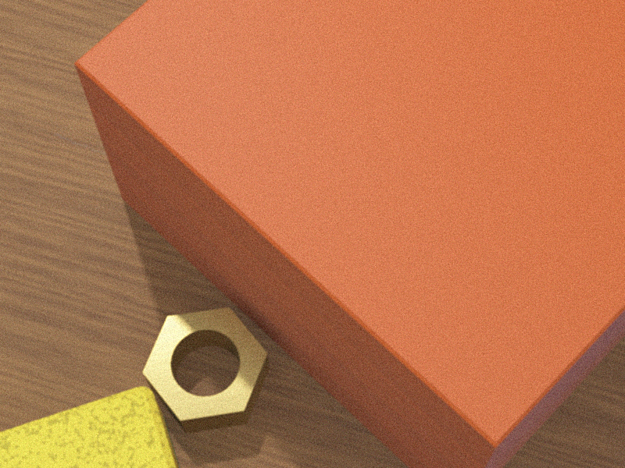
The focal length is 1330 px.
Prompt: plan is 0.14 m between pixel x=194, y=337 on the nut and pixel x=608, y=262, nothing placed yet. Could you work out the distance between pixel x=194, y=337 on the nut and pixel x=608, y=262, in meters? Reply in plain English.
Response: I'd say 0.13 m.

